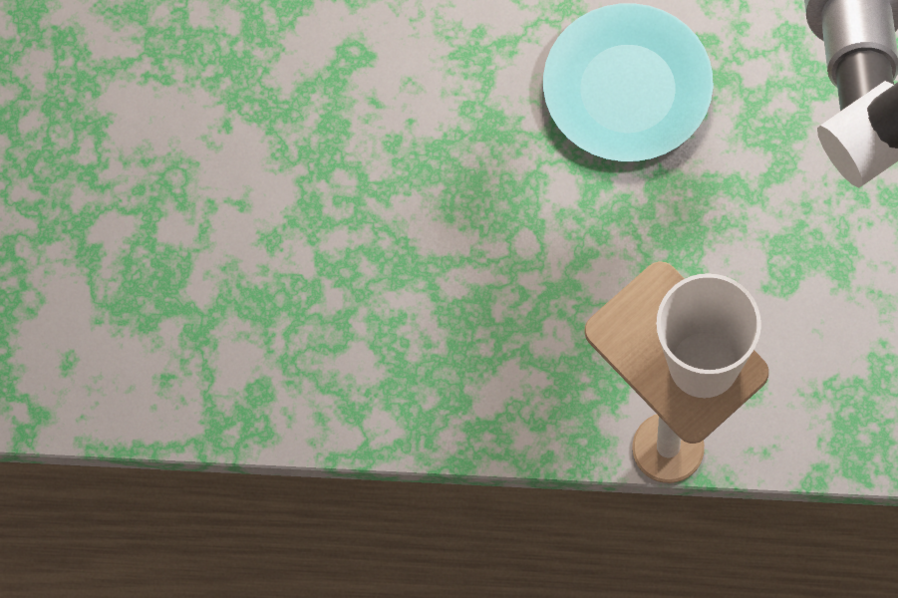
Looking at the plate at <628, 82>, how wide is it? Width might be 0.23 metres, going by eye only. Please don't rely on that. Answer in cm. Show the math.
Depth ≈ 275.7 cm
Edge pixels: (543, 82), (712, 82)
Size in pixels = 712 − 543 = 169 px
Focal length ≈ 3000 px
True size = depth × size in pixels ÷ focal length = 275.7 × 169 ÷ 3000 = 15.5 cm
